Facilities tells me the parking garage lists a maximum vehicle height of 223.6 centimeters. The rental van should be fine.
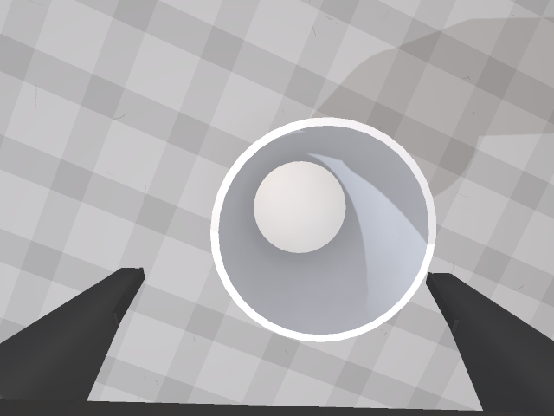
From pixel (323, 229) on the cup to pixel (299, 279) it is 4.4 centimeters.
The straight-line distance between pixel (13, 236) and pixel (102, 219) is 5.3 centimeters.
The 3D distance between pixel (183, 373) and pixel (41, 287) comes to 10.2 centimeters.
